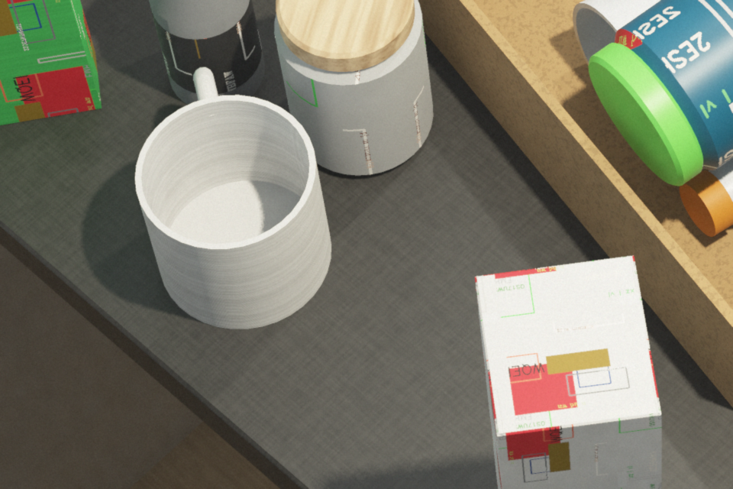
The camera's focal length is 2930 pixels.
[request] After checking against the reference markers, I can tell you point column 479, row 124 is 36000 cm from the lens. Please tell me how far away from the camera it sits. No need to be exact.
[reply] I think there's been a mix-up: it looks like 149 cm, not 36000 cm.
